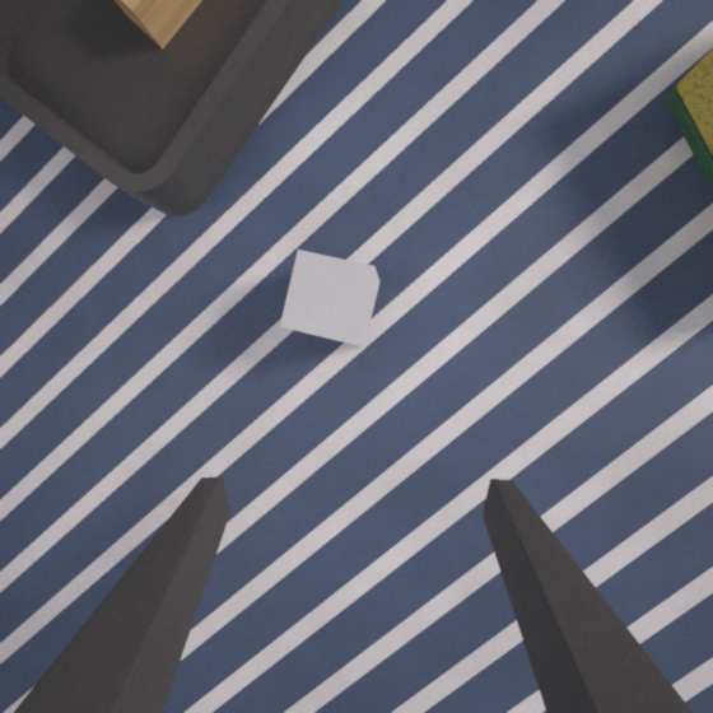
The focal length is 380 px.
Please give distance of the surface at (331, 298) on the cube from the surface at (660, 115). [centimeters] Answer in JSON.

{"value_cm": 15.3}

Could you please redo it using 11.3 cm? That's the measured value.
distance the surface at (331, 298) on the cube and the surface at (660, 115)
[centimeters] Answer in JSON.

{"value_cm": 11.3}

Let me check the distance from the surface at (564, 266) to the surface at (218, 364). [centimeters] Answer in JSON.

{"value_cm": 11.7}

